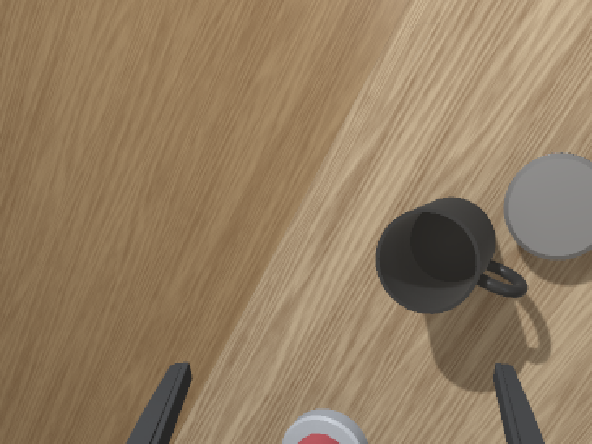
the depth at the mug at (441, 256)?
53.2 cm
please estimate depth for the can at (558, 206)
45.8 cm
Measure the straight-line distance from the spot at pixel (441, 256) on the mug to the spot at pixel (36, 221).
126 cm
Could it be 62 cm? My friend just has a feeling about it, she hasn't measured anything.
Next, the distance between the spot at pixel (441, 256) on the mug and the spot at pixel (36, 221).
126 cm
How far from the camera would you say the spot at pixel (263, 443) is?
63.8 cm
